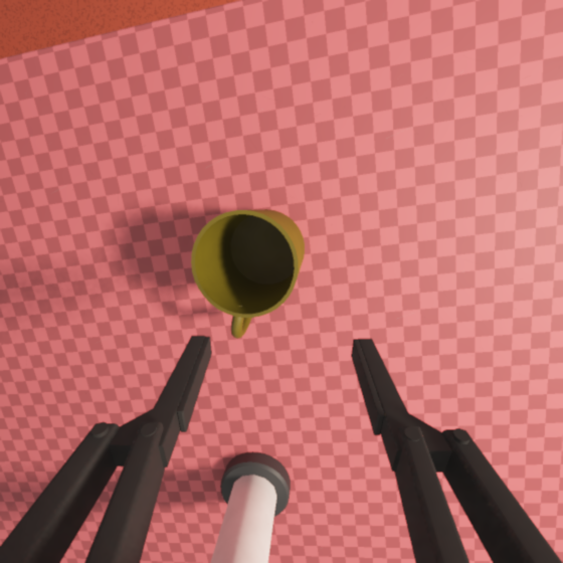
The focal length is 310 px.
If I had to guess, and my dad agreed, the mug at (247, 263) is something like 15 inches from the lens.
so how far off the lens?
13.4 inches
